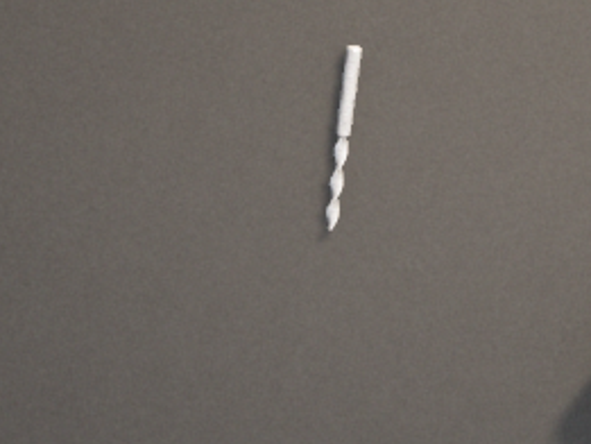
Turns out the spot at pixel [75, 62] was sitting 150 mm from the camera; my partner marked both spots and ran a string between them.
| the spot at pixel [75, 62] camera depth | 150 mm |
